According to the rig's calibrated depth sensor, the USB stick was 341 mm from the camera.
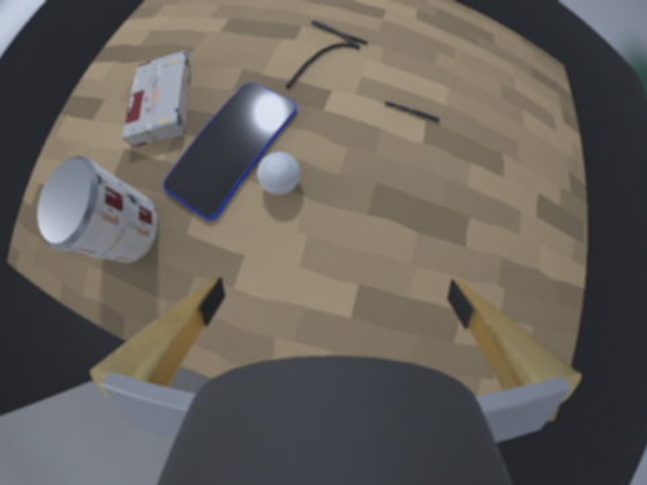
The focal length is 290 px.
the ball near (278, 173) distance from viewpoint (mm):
239
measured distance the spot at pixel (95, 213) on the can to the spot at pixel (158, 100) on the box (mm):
170
